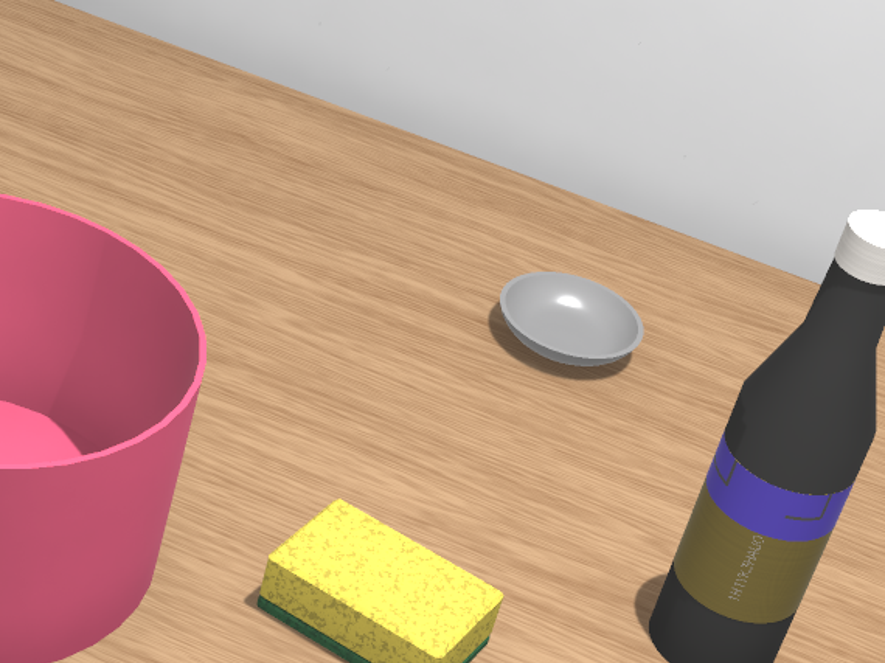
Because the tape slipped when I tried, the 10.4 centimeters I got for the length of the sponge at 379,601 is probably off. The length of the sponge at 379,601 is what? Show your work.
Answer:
Distance ≈ 102.2 cm
Opposite edges: (284, 542), (474, 656)
Span in pixels = √((474 - 284)² + (656 - 542)²) = 222 px
Focal length ≈ 2300 px
True span = distance · span in pixels / focal length = 102.2 · 222 / 2300 = 9.9 cm
